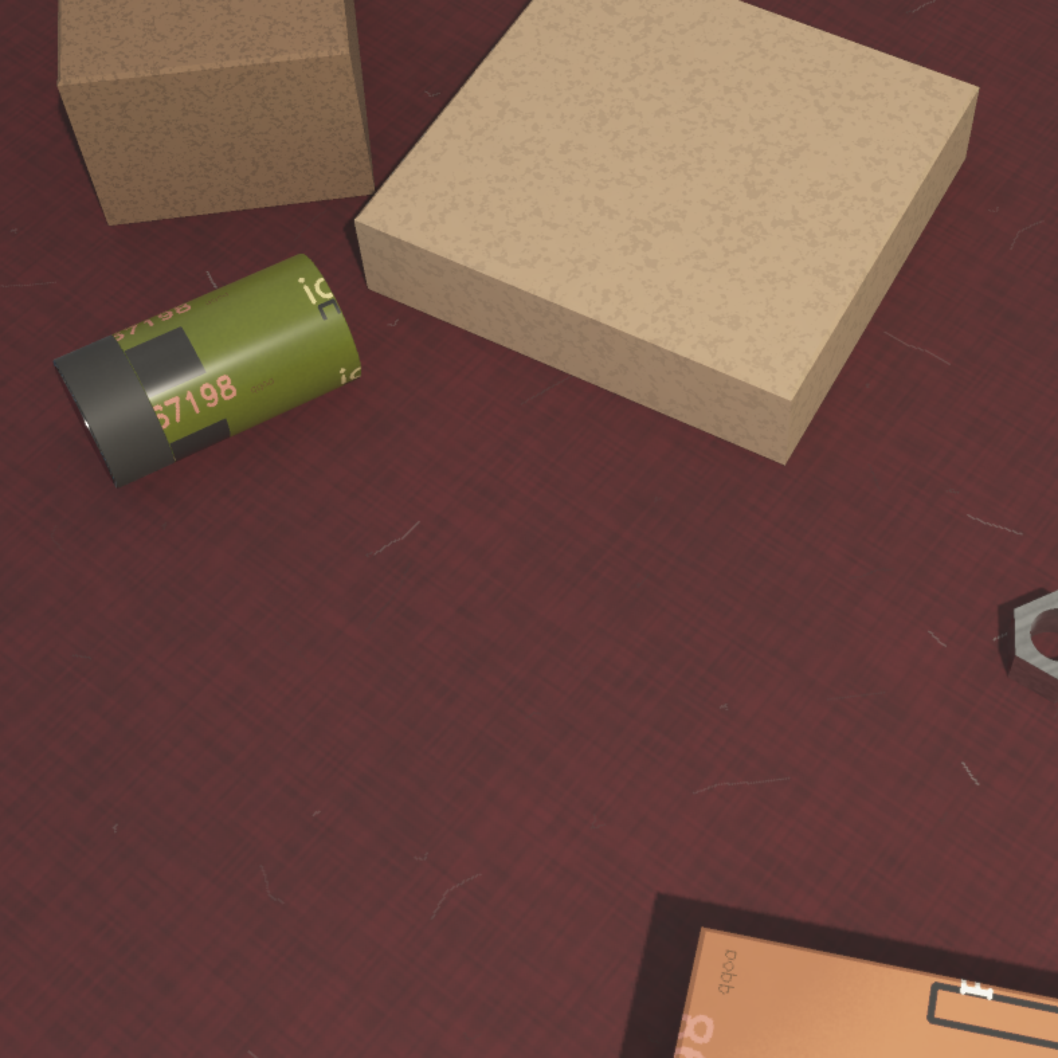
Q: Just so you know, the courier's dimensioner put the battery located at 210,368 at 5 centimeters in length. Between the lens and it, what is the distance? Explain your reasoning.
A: True span ≈ 5.0 cm (given)
Edges: (82, 425), (338, 308)
Apparent span = √((338 − 82)² + (425 − 308)²) = 281 px
Focal length ≈ 1870 px
Depth = focal length × true span ÷ apparent span = 1870 × 5.0 ÷ 281 = 33.3 cm
